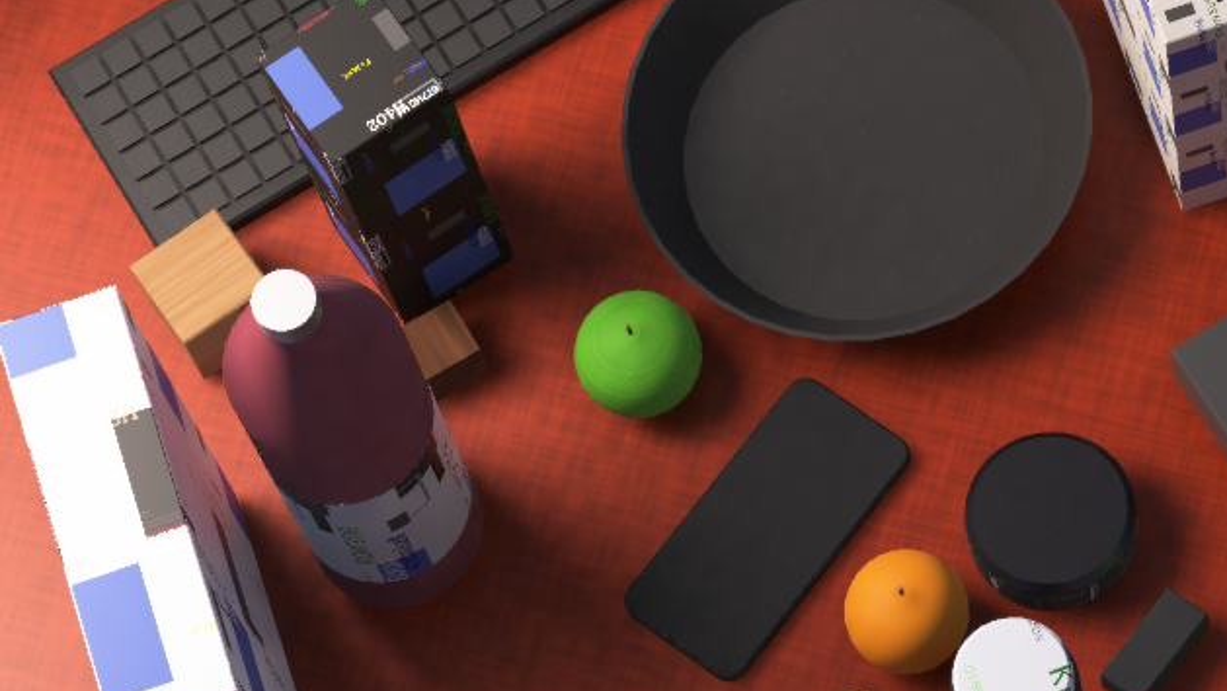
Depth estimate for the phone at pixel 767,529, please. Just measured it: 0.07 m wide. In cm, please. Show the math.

Actual size ≈ 7.0 cm (your figure)
Edges: (712, 485), (824, 573)
Apparent size = √((824 - 712)² + (573 - 485)²) = 142 px
Focal length ≈ 5750 px
Distance = focal length × actual size / apparent size = 5750 × 7.0 / 142 = 283.5 cm
